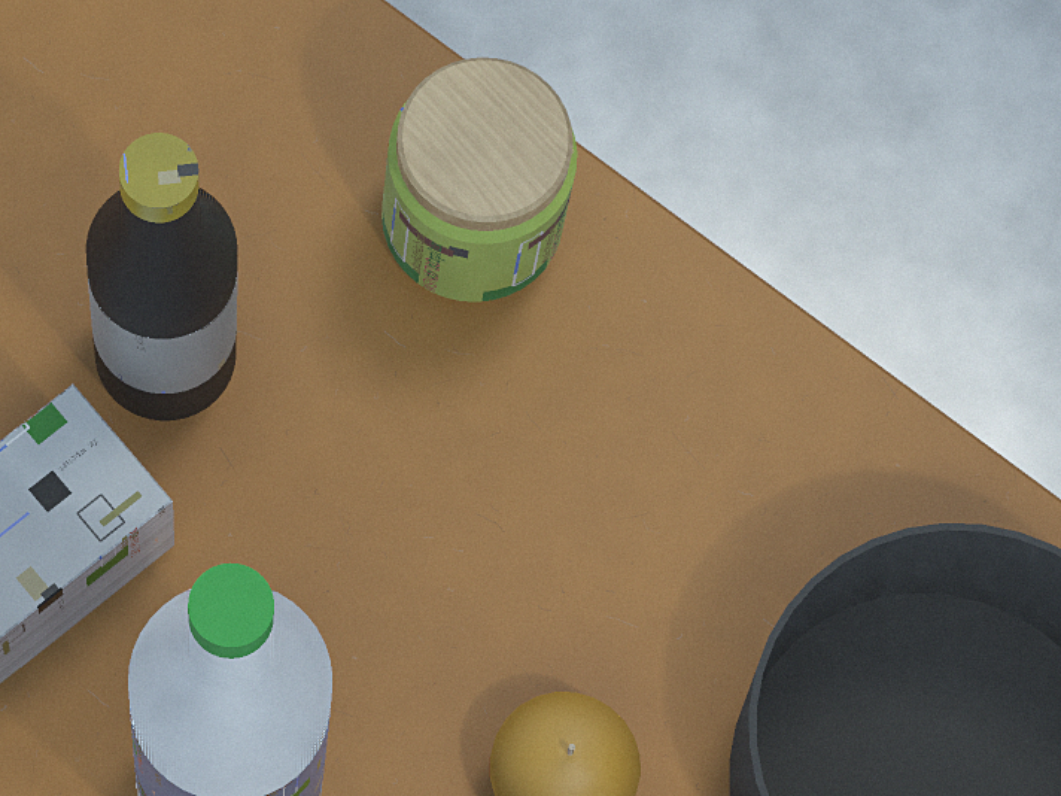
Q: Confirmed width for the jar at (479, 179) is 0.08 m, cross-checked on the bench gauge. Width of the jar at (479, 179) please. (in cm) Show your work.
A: Real size ≈ 8.0 cm, as given
Answer: 8.0 cm
